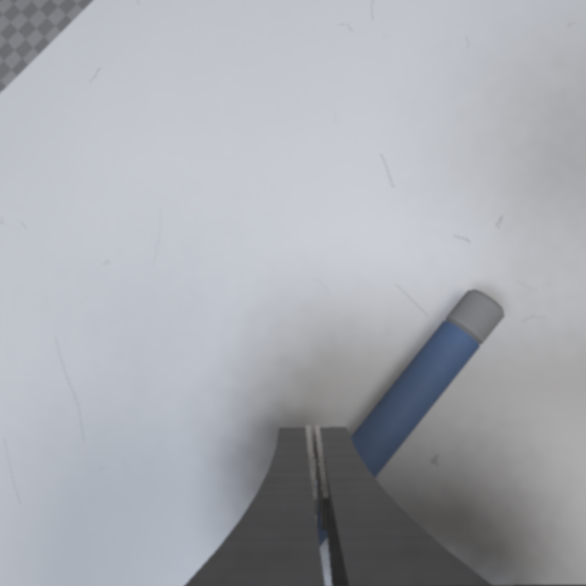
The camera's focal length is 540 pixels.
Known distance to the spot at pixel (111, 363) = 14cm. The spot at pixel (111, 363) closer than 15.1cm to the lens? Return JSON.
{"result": true}

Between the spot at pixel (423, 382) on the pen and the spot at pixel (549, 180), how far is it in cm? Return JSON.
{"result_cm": 5.6}

